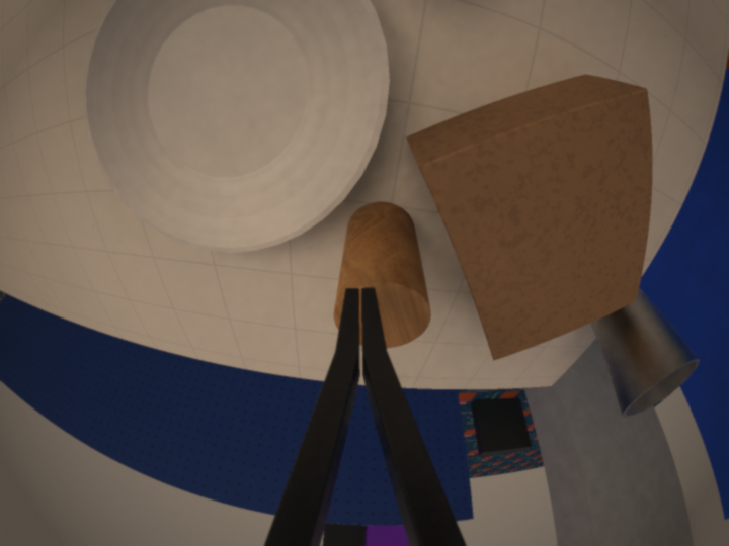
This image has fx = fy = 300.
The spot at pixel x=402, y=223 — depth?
144 mm

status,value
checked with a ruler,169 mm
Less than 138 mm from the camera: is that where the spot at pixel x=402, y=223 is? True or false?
False

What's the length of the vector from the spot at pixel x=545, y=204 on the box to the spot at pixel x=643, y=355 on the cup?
153 mm

